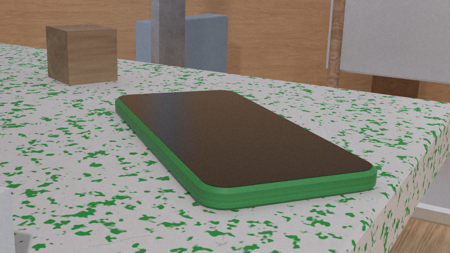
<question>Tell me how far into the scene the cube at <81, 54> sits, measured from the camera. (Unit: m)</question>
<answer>0.377 m.</answer>
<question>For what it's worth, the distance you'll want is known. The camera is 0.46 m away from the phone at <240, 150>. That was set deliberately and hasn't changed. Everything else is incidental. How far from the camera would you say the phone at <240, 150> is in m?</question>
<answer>0.46 m.</answer>
